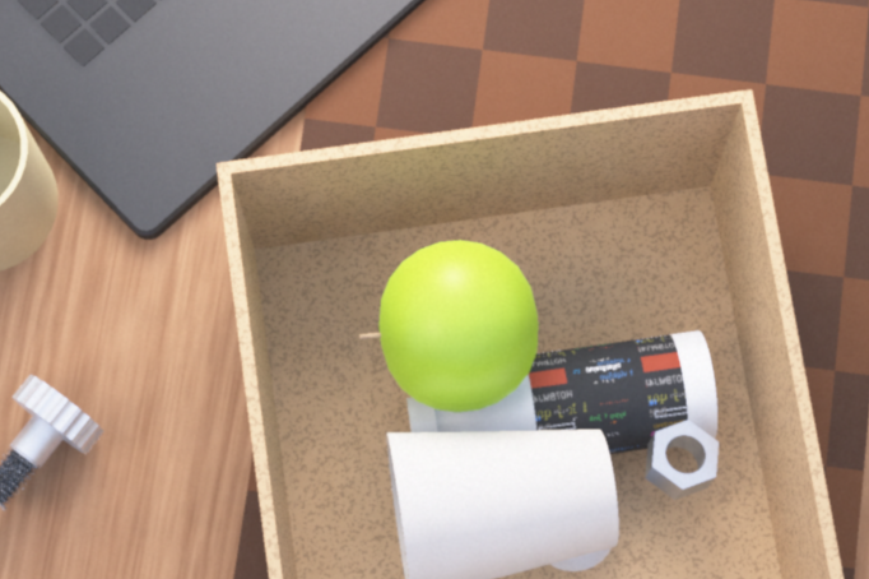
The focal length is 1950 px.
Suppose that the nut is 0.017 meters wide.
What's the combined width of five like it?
0.085 meters
